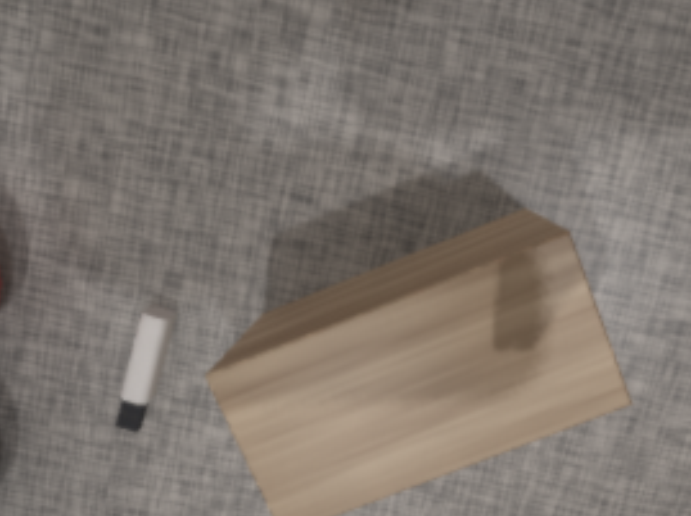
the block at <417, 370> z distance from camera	18.3 cm
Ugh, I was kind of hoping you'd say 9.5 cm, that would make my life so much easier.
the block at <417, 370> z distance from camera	18.3 cm
